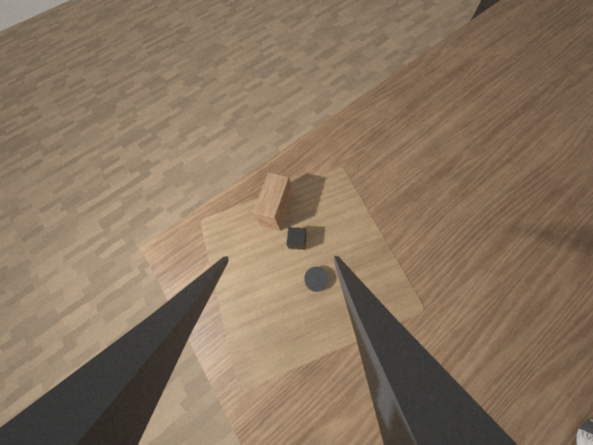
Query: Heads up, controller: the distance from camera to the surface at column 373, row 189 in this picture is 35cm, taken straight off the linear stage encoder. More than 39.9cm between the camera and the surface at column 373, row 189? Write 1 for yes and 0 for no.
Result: 0
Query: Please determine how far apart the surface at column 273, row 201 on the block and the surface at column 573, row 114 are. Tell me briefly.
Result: It comes to 51.4cm.
